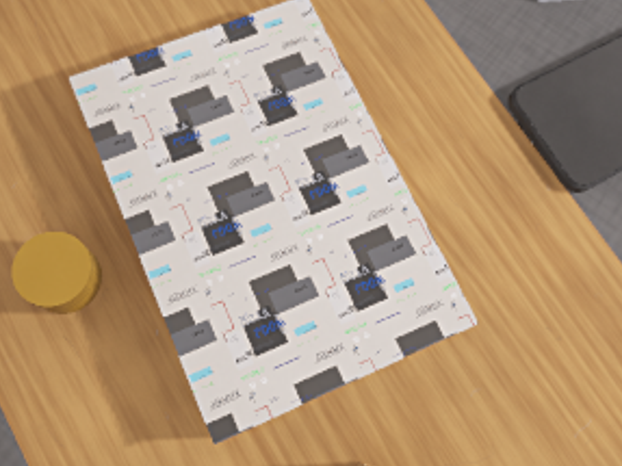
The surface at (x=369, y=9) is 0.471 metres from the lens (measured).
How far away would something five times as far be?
It works out to 2.355 metres.

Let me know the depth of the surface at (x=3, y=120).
The z-distance from the camera to the surface at (x=3, y=120) is 0.418 metres.

